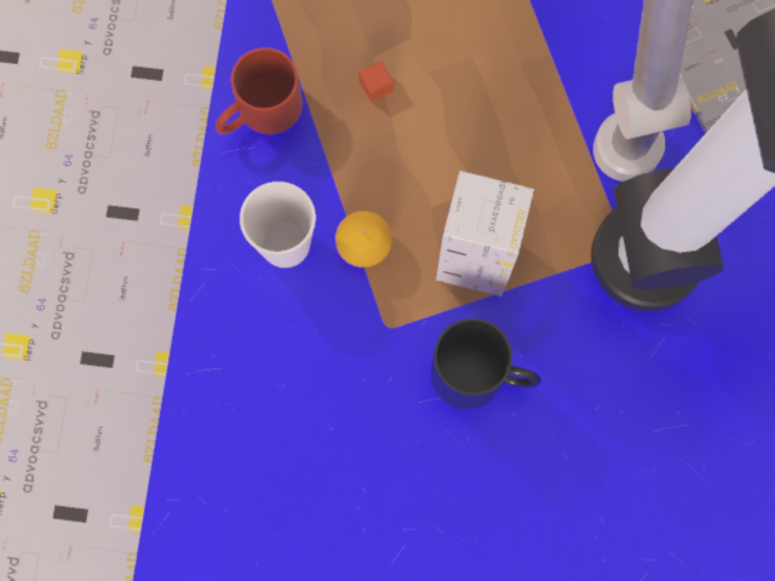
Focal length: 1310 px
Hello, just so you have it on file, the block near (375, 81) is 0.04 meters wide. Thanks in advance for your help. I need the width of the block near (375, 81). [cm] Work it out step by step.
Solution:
True size = 4.0 cm (given)
No estimate is needed, so the answer is 4.0 cm.
